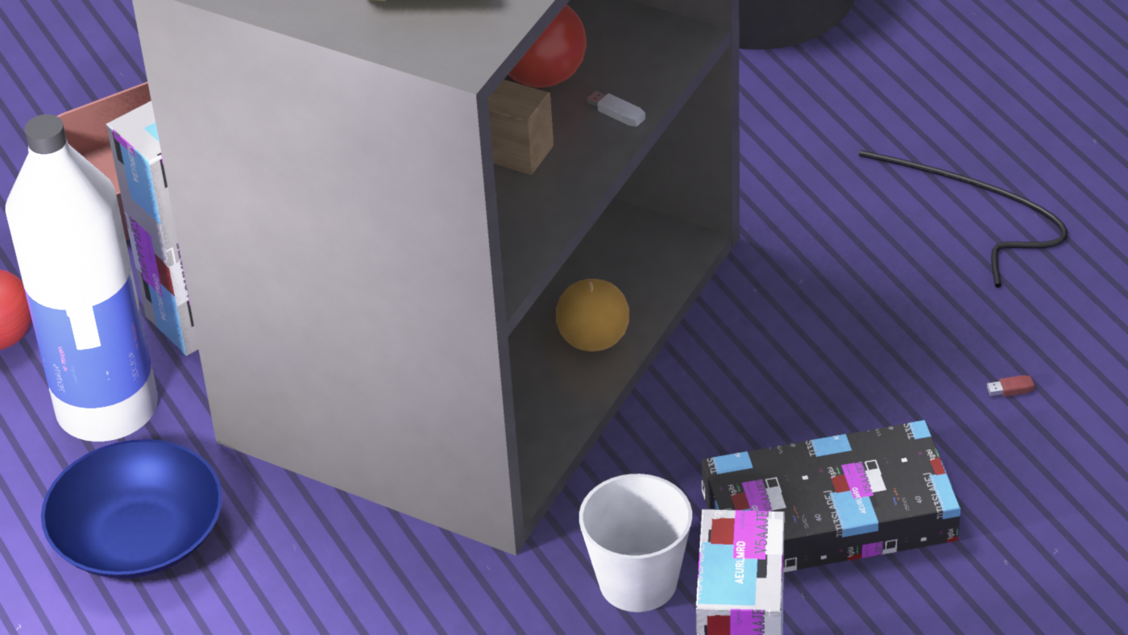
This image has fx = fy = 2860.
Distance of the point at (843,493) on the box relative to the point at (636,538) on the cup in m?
0.17

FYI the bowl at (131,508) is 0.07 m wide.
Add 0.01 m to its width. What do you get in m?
0.08

